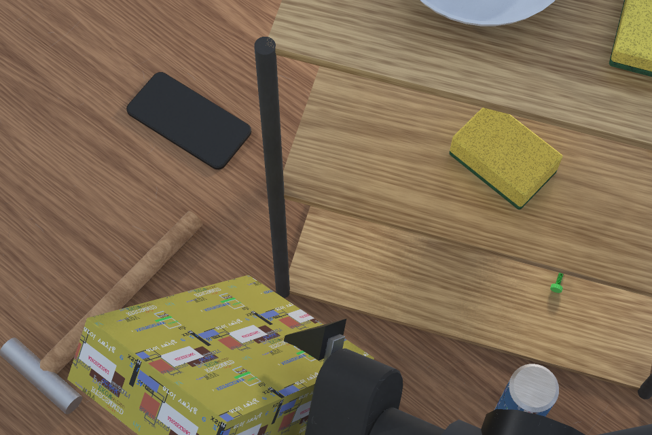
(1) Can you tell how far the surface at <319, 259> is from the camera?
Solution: 1422mm
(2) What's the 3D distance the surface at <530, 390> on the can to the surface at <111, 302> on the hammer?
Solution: 504mm
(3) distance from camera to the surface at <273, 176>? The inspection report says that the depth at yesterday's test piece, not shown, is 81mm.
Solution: 1112mm
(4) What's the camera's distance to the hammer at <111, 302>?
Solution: 1380mm
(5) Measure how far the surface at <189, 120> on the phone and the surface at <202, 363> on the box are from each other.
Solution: 618mm
